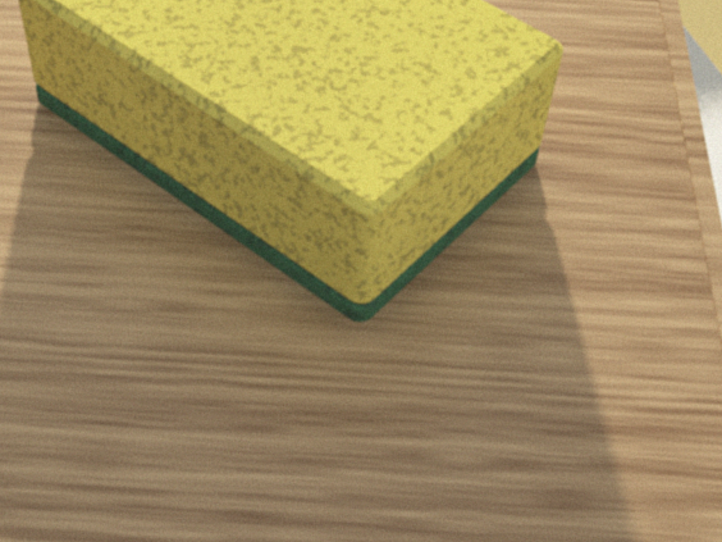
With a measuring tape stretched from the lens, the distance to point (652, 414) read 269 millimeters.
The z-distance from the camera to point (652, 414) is 269 millimeters.
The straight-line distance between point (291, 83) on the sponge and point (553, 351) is 84 millimeters.
